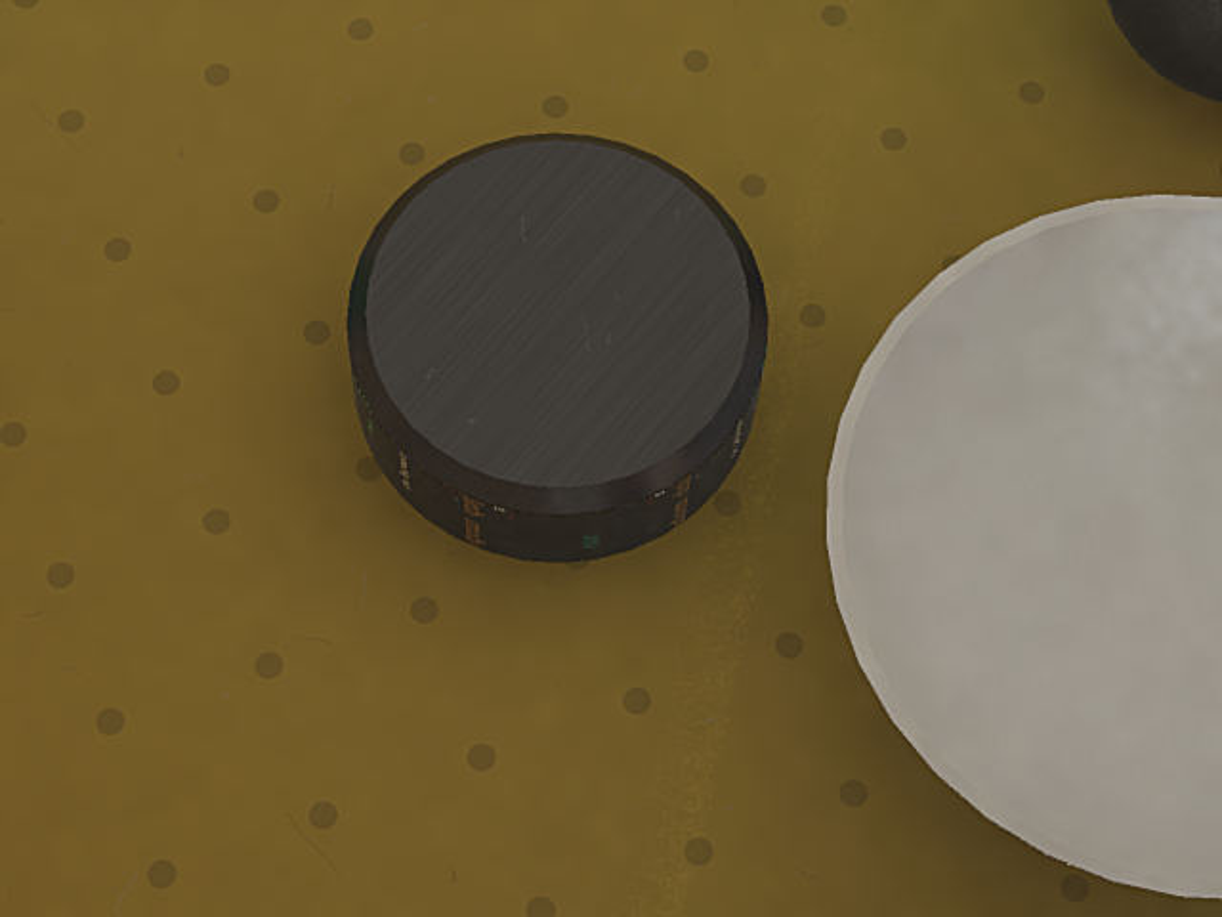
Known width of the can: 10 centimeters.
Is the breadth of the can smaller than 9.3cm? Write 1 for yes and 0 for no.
0
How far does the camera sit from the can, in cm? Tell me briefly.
69.9cm from the camera.
